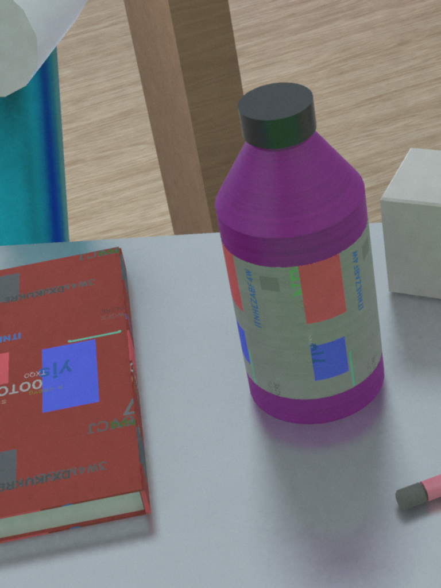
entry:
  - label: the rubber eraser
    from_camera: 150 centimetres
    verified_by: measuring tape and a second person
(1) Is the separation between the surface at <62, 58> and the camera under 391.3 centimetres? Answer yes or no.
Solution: yes
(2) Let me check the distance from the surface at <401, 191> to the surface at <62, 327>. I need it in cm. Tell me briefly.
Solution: 17.6 centimetres or so.
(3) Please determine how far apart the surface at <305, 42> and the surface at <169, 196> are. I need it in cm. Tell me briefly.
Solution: 104.8 centimetres
